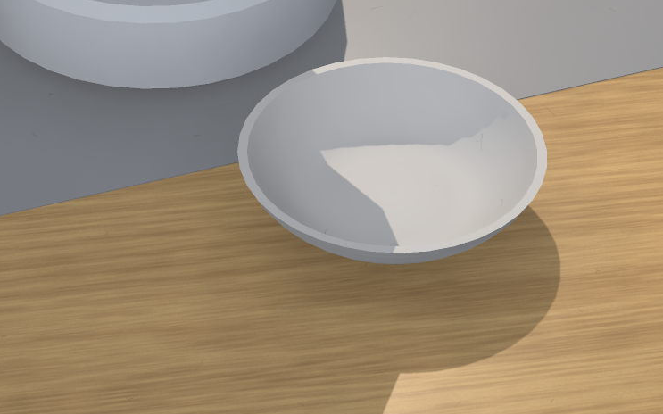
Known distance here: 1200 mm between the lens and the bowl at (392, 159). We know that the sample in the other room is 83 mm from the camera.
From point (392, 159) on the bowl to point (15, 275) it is 168 mm.
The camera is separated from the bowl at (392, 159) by 1200 mm.
